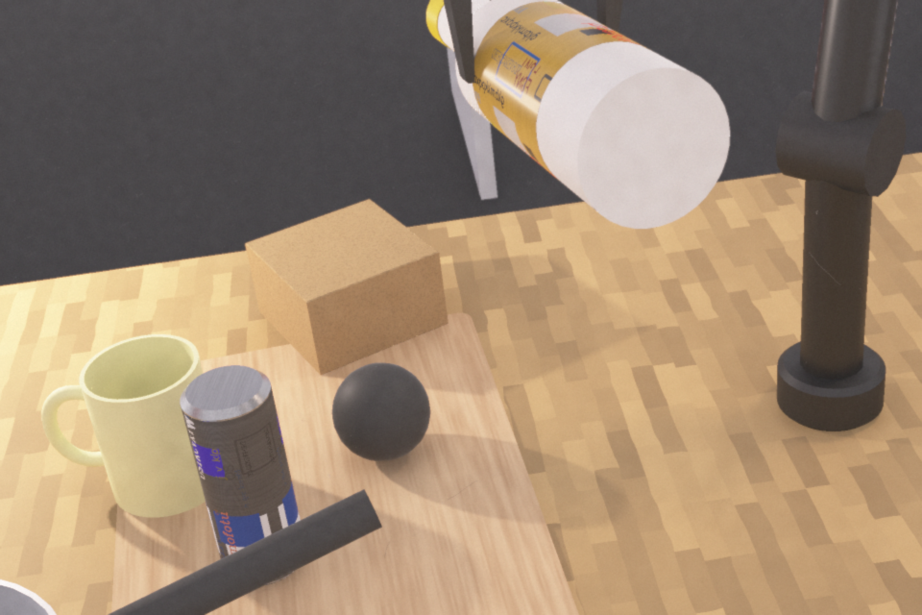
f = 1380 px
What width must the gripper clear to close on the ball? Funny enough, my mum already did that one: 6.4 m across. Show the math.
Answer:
6.4 m can't be right, so I'll go by the picture.
Depth ≈ 91.7 cm
Edges: (346, 377), (415, 446)
Span in pixels = √((415 − 346)² + (446 − 377)²) = 98 px
Physical span = depth × span in pixels ÷ focal length = 91.7 × 98 ÷ 1380 = 6.5 cm
